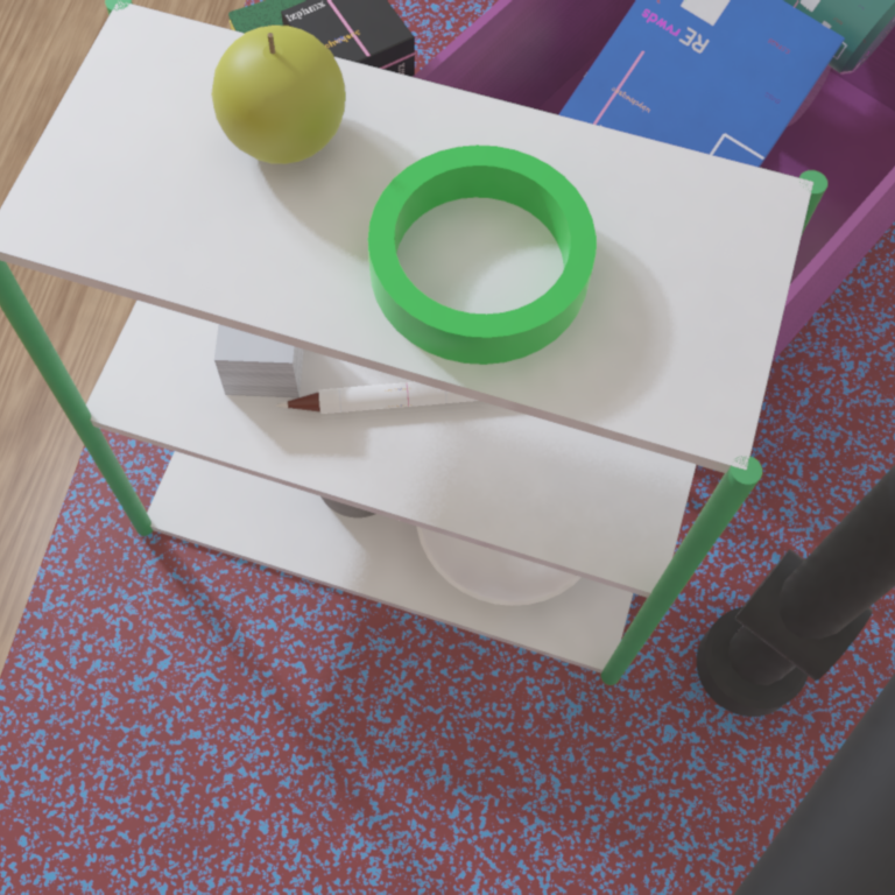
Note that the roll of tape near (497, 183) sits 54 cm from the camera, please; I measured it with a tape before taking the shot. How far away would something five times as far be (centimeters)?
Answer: 270 cm.
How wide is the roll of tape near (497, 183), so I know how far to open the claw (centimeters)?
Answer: Approx. 9.7 cm.
